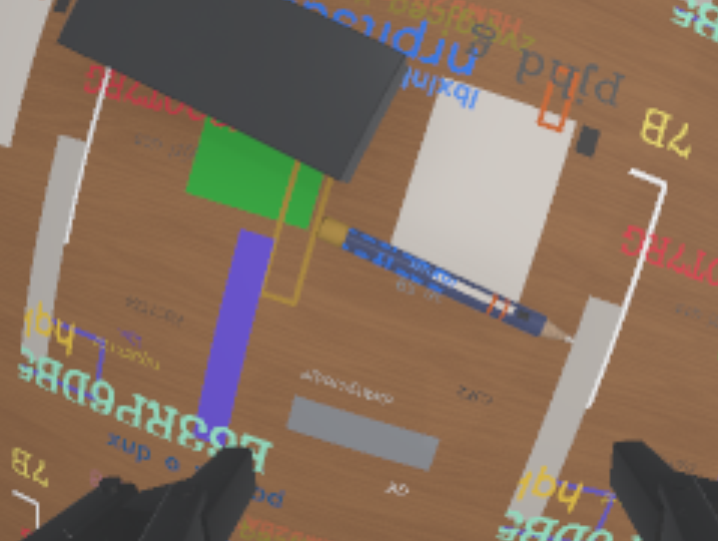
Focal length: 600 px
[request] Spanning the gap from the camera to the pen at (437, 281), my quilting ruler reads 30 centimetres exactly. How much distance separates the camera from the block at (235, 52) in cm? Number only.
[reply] 27
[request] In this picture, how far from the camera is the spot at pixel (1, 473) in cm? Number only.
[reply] 36
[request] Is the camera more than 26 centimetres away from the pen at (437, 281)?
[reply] Yes
